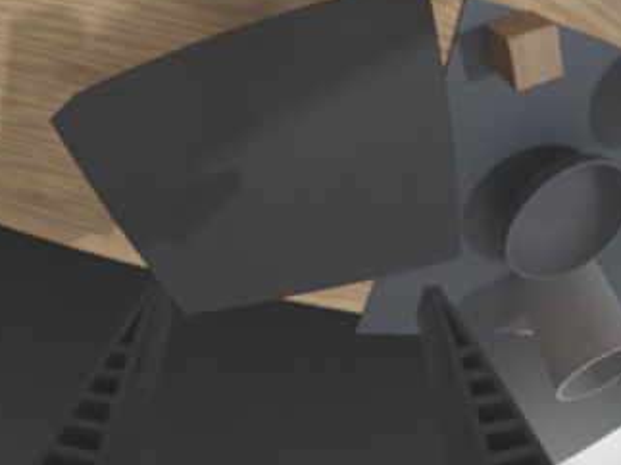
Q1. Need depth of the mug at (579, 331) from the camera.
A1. Around 24.5cm.

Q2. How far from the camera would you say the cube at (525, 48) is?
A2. Around 16.4cm.

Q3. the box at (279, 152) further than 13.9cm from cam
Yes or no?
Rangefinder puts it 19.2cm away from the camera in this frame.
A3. Yes.

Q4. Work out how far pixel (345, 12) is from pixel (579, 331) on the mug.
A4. Around 25.2cm.

